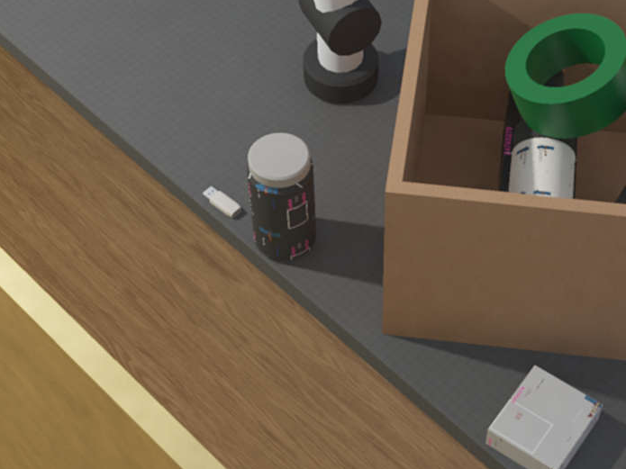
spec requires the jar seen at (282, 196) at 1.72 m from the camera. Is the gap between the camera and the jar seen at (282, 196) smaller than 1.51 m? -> Yes
